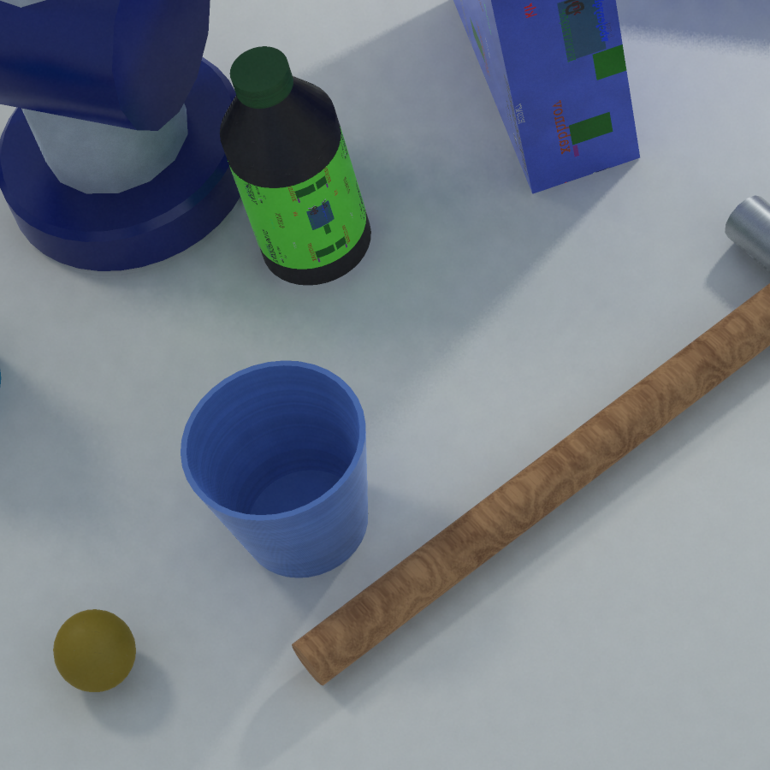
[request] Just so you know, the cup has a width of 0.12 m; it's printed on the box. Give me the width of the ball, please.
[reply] 0.05 m
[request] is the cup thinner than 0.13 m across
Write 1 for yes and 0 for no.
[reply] 1
